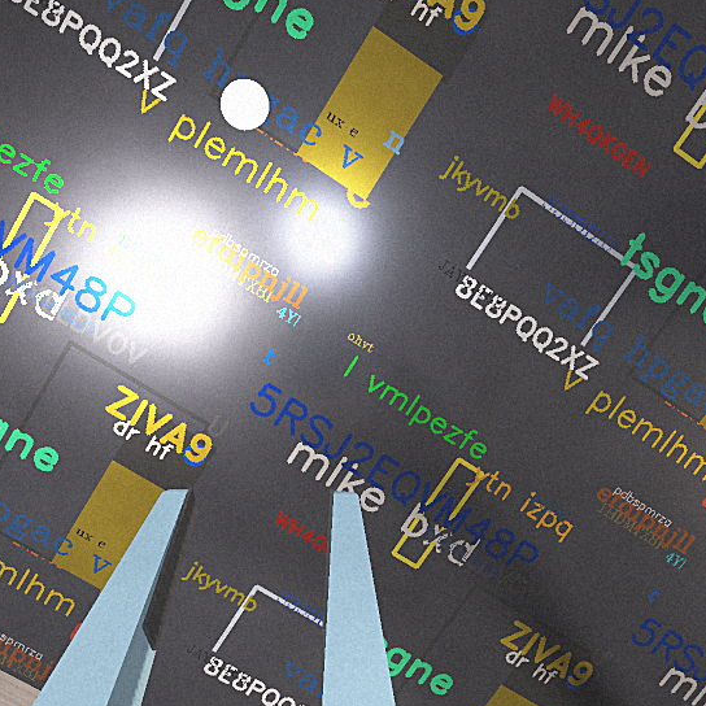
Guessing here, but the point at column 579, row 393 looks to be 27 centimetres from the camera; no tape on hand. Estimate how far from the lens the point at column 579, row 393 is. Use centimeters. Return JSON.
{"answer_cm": 29}
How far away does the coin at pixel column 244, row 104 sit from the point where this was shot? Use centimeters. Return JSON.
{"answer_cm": 26.2}
